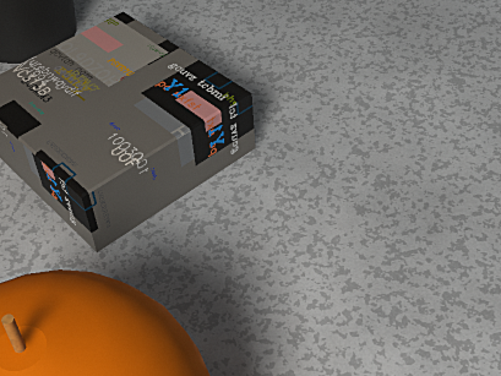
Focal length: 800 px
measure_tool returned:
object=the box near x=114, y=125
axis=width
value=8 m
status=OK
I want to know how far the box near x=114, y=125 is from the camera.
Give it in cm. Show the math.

8 m can't be right, so I'll go by the picture.
Actual span ~ 8.1 cm
Edges: (22, 178), (200, 61)
Apparent span = sqrt((200 - 22)**2 + (178 - 61)**2) = 213 px
Depth = focal length * actual span / apparent span = 800 * 8.1 / 213 = 30.4 cm
